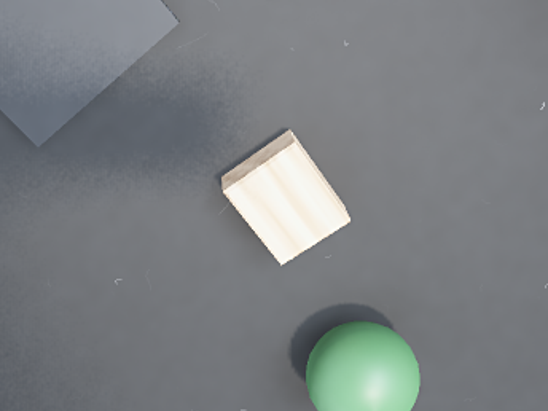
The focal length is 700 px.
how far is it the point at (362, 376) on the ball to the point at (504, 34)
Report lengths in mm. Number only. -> 124
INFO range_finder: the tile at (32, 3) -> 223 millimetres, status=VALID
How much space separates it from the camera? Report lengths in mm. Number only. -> 223
